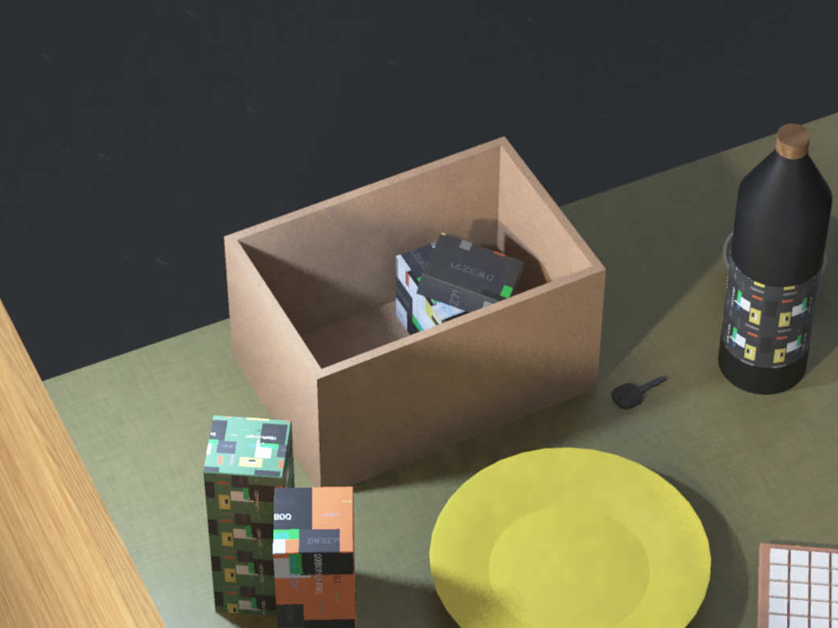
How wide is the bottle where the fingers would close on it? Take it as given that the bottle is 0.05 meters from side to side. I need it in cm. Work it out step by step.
Actual size = 5.0 cm (your figure)
So the width is 5.0 cm.
